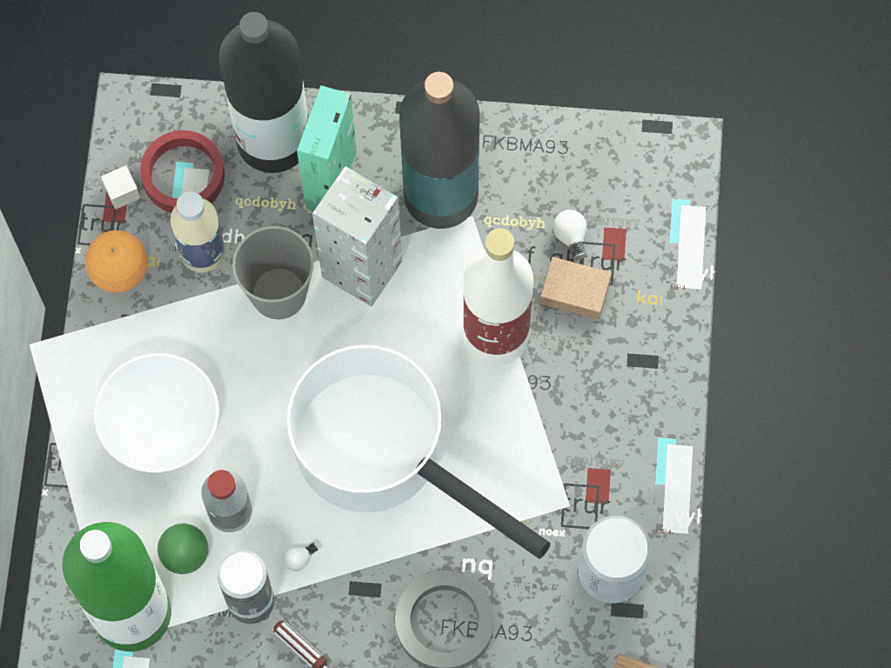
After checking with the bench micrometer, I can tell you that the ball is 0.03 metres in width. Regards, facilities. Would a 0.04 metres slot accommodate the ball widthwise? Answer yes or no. Yes.
